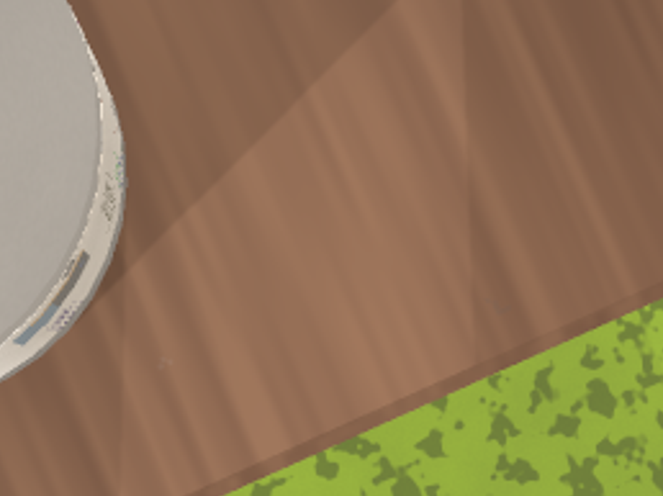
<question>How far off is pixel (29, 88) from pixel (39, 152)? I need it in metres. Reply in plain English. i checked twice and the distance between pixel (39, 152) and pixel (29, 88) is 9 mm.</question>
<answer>Straight line: 0.009 meters.</answer>
